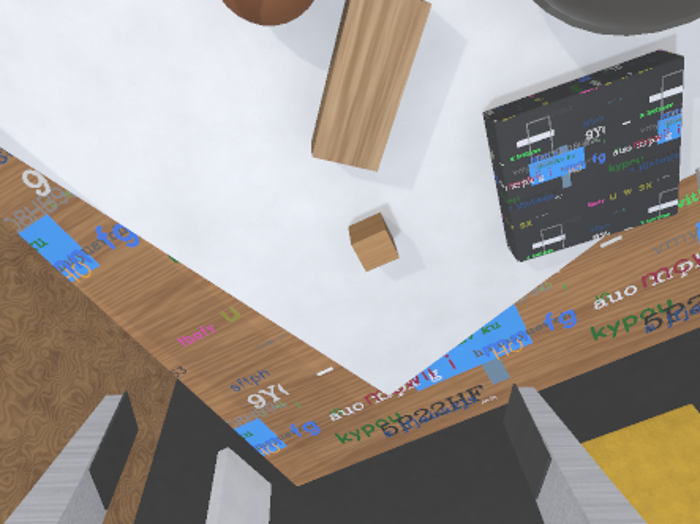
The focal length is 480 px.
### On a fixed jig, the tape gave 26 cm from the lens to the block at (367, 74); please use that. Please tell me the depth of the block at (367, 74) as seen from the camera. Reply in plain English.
Depth: 26 cm.

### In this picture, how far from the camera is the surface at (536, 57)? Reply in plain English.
That's 28.9 cm.

